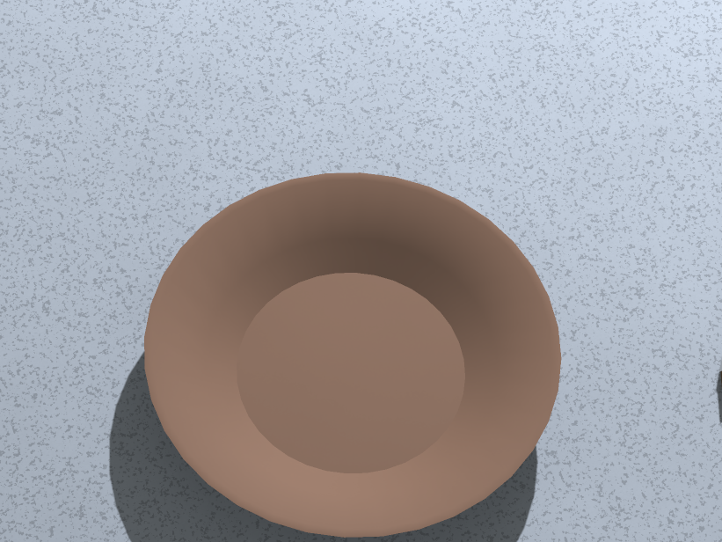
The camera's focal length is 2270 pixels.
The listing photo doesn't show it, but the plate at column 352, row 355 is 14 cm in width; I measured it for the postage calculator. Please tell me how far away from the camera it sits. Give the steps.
Actual span ≈ 14.0 cm (as stated)
Endpoints: (144, 355), (560, 355)
Span in the image = 560 - 144 = 416 px
Distance from the camera = focal length × actual span / span in the image = 2270 × 14.0 / 416 = 76.4 cm
